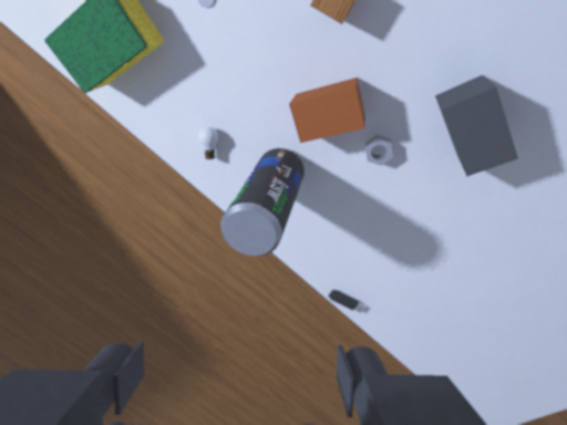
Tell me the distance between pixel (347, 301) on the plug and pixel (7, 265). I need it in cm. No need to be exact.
170 cm

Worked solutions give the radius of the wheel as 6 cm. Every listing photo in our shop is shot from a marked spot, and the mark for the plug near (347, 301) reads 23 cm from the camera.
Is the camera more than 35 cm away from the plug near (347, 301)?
no

